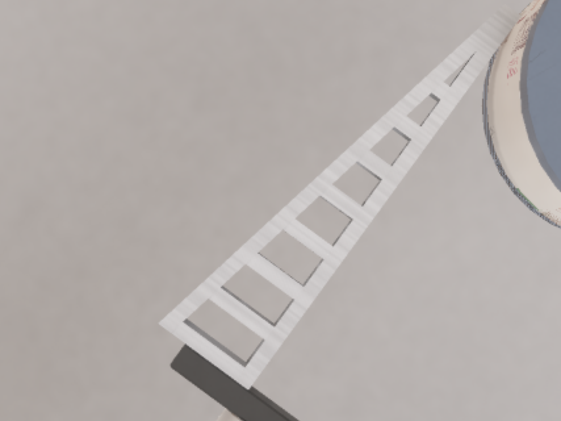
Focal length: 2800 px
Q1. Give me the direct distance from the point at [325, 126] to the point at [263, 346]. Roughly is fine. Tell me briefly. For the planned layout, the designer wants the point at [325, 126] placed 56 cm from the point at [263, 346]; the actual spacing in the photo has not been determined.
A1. As the crow flies, the point at [325, 126] to the point at [263, 346] is 24 cm.

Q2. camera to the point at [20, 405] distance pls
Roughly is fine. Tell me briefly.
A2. The point at [20, 405] is at a depth of 82 cm.

